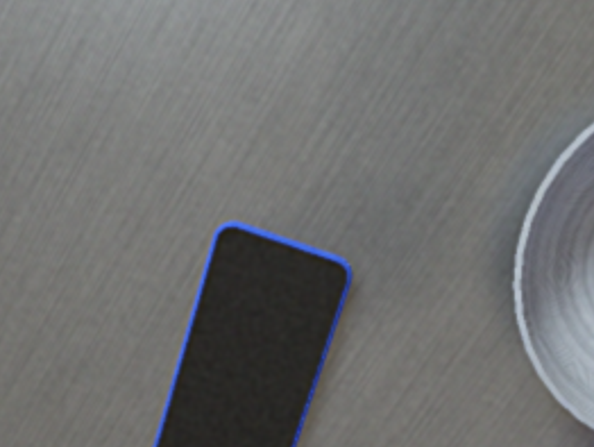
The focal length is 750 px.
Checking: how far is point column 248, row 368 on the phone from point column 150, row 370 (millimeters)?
53
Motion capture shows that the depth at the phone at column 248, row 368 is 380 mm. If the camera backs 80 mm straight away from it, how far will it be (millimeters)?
460
